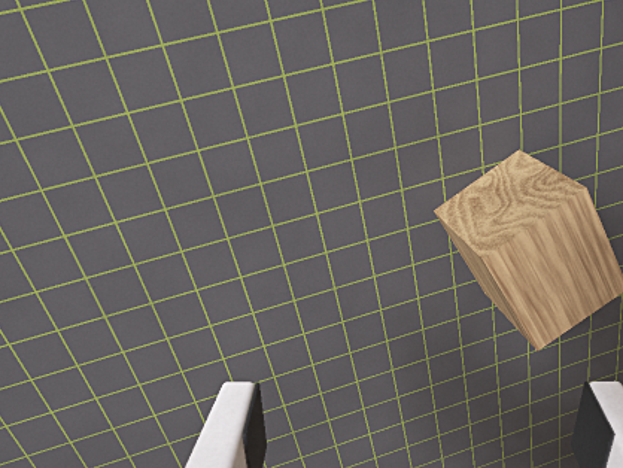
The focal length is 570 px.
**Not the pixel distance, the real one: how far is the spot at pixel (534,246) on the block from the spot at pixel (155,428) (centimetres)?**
around 18.4 cm

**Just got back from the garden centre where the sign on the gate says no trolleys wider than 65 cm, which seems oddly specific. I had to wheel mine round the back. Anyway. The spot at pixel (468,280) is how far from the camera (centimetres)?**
around 26.3 cm

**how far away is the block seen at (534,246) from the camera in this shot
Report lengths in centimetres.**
around 20.2 cm

